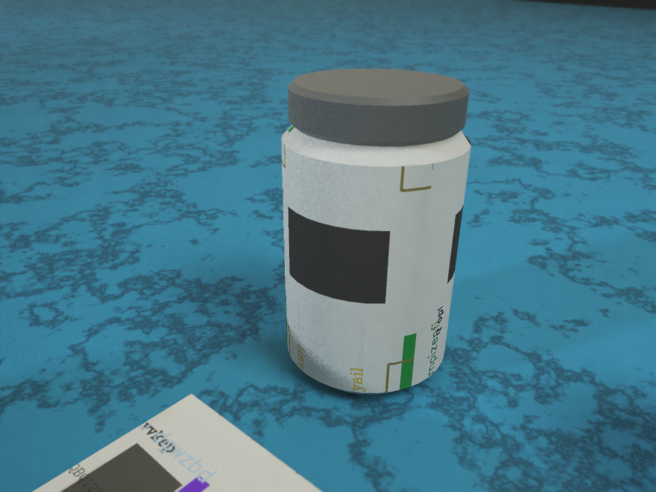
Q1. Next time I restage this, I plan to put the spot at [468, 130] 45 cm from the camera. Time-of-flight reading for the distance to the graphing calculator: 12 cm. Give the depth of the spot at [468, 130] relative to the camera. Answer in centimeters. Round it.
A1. ~60 cm

